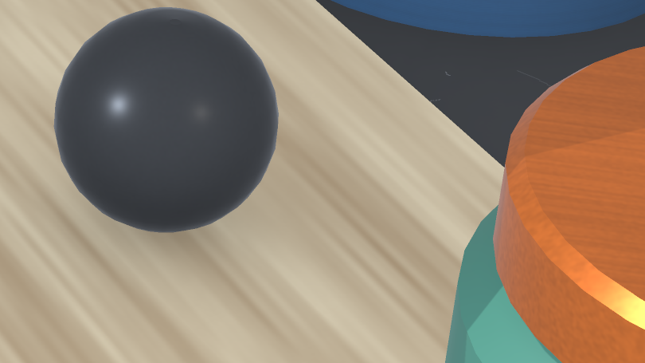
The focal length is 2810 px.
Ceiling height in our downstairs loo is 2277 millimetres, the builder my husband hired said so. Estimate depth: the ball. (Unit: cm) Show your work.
Actual span ≈ 3.7 cm
Opposite edges: (86, 40), (245, 199)
Span in pixels = √((245 − 86)² + (199 − 40)²) = 225 px
Depth = focal length × actual span / span in pixels = 2810 × 3.7 / 225 = 46.2 cm
